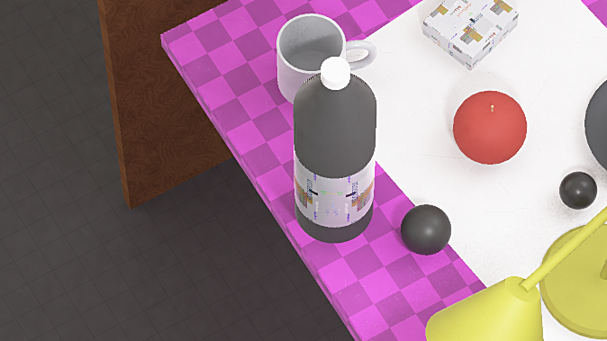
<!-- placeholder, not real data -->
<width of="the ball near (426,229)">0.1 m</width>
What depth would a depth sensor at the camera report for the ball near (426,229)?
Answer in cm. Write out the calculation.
Real size ≈ 5.4 cm
Edge pixels: (401, 229), (450, 229)
Size in pixels = 450 - 401 = 49 px
Focal length ≈ 2870 px
Depth = focal length * real size / size in pixels = 2870 * 5.4 / 49 = 316.3 cm
